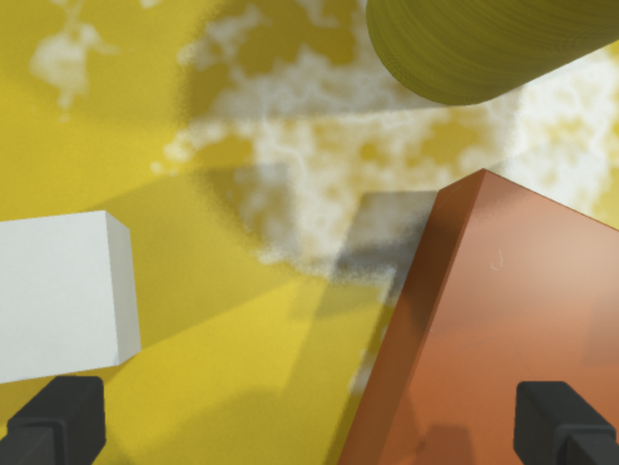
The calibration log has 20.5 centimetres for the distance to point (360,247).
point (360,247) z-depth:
20.5 centimetres
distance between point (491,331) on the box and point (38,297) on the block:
13.1 centimetres
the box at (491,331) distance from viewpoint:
16.9 centimetres
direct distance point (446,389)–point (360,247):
6.2 centimetres
